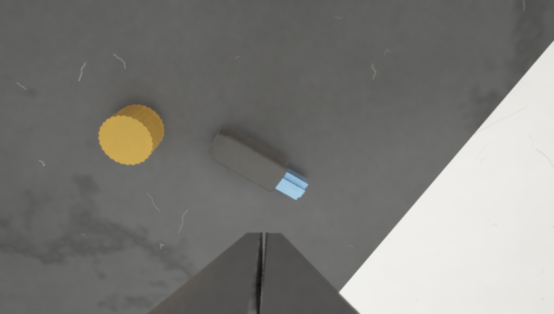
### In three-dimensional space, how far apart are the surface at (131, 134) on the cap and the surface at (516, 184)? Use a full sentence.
In the real scene, the surface at (131, 134) on the cap and the surface at (516, 184) are separated by 0.218 meters, point to point.

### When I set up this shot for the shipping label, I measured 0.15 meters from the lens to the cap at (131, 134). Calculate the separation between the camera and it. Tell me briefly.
The camera depth at the cap at (131, 134) is 0.15 meters.

